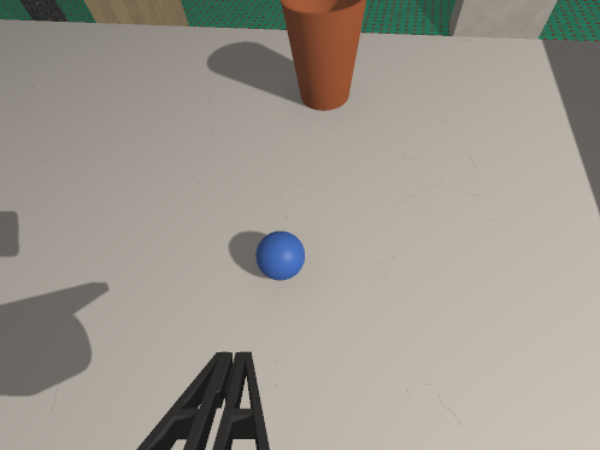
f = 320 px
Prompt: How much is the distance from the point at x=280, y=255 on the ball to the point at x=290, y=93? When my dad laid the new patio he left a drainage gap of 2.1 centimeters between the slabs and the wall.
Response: 26.5 centimeters

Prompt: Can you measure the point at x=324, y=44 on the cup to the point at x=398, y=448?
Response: 34.2 centimeters

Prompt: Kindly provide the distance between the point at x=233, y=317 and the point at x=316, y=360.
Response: 7.2 centimeters

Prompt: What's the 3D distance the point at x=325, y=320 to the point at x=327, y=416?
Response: 6.4 centimeters

